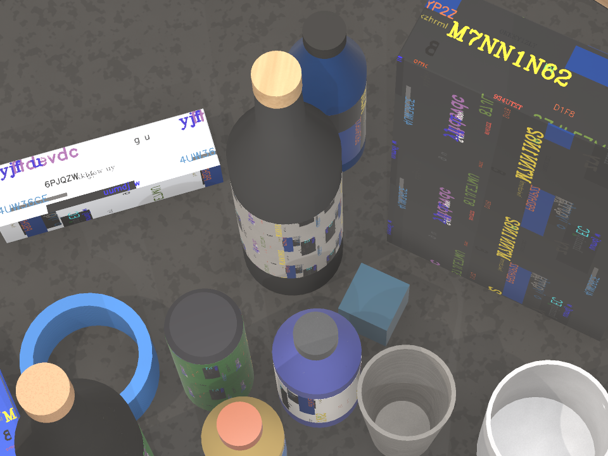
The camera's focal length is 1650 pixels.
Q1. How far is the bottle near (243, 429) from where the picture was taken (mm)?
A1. Approximately 1084 millimeters

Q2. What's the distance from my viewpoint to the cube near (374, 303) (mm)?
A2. Approximately 1195 millimeters

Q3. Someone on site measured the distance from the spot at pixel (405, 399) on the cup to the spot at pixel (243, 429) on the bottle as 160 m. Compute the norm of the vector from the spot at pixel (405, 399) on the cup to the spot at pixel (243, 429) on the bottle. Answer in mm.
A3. 160 m can't be right. It looks like about 164 millimeters.

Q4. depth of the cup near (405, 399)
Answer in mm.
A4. Approximately 1202 millimeters

